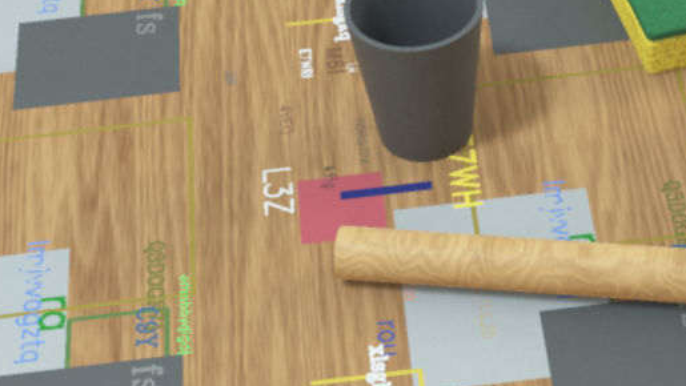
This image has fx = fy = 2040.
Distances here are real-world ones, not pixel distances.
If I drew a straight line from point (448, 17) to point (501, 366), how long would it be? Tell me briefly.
Just about 0.187 meters.
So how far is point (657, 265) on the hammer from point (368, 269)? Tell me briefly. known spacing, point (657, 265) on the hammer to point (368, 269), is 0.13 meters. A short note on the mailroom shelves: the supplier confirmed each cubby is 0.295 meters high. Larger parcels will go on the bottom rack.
0.13 meters, going by the figure you gave.
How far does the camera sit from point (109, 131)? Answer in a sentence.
The camera is 1.024 meters from point (109, 131).
